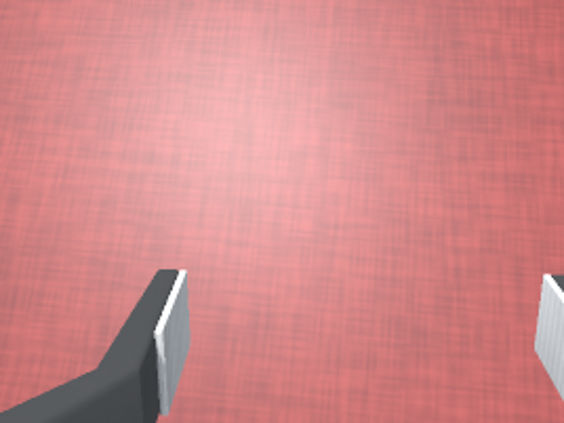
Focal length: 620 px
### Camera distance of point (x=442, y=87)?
235 mm

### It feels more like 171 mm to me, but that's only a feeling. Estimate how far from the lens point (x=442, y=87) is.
235 mm

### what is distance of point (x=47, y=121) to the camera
247 mm

